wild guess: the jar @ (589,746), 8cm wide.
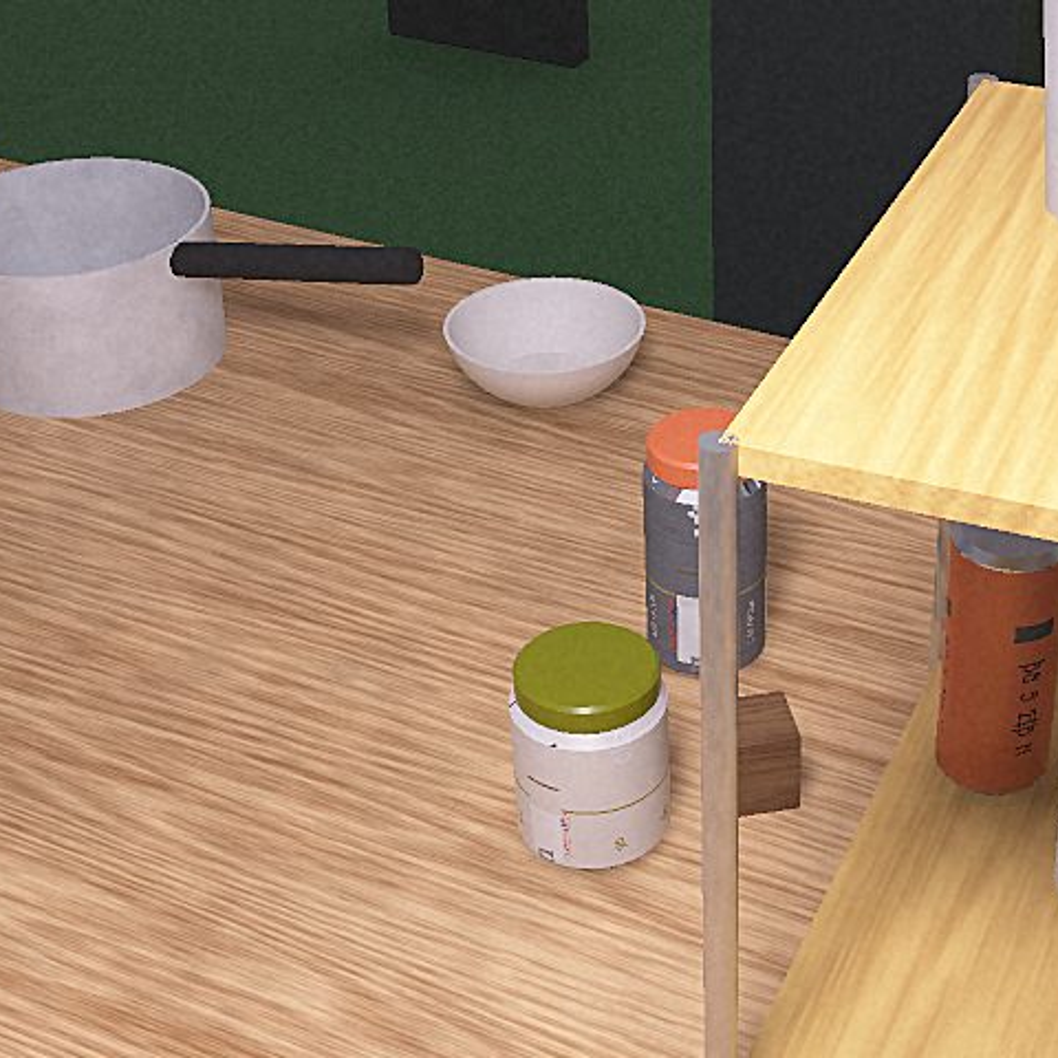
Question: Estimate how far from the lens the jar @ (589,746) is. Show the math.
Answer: Physical size ≈ 6.7 cm
Endpoints: (513, 748), (667, 741)
Size in pixels = √((667 - 513)² + (748 - 741)²) = 154 px
Focal length ≈ 2040 px
Depth = focal length · physical size / size in pixels = 2040 · 6.7 / 154 = 88.8 cm
